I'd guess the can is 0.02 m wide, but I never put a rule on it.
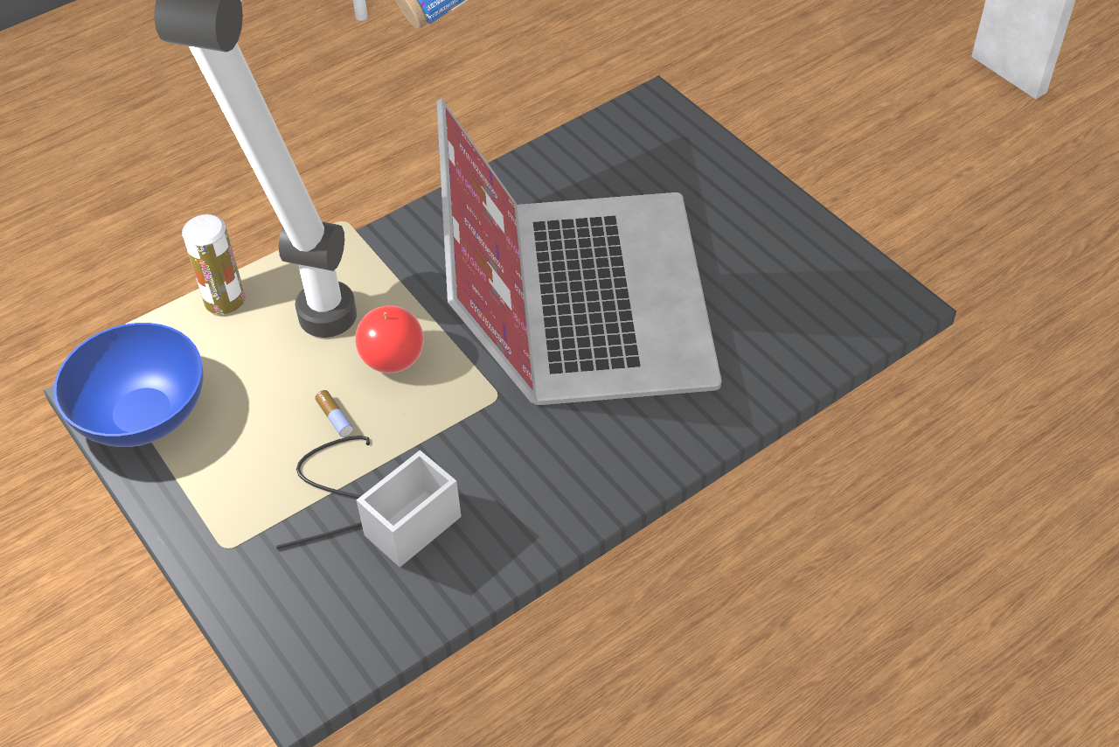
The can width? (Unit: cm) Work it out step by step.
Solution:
Distance from the camera: about 175.1 cm
Edges: (193, 270), (234, 258)
Size in pixels = sqrt((234 - 193)^2 + (270 - 258)^2) = 43 px
Focal length: about 1420 px
True size = distance from the camera * size in pixels / focal length = 175.1 * 43 / 1420 = 5.3 cm
